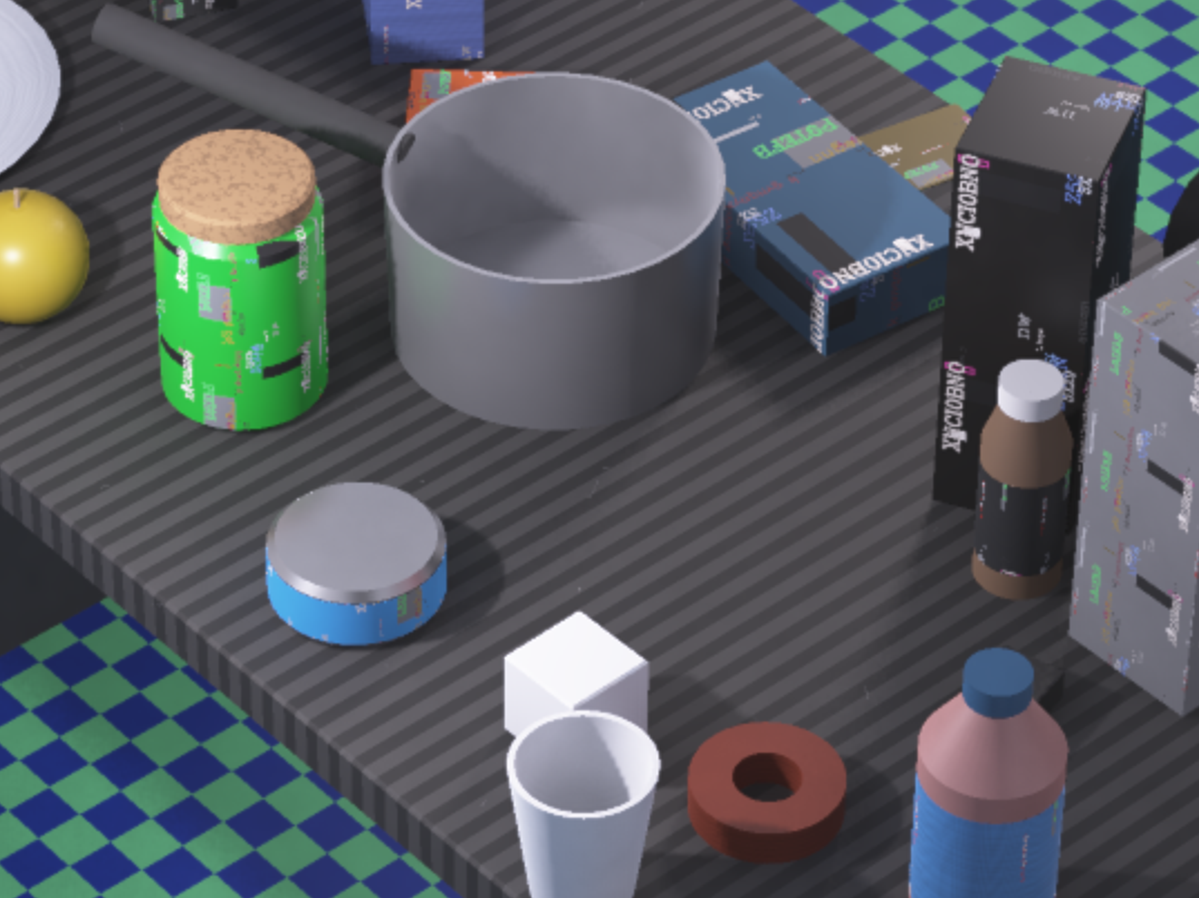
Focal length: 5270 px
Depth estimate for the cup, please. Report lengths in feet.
The camera is 7.7 ft from the cup.
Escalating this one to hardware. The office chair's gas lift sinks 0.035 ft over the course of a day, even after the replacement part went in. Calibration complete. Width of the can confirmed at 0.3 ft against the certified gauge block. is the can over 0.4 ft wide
no
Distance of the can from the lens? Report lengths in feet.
8.9 ft from the camera.
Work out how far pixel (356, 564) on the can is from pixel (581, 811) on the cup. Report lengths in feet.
I get 0.7 ft.
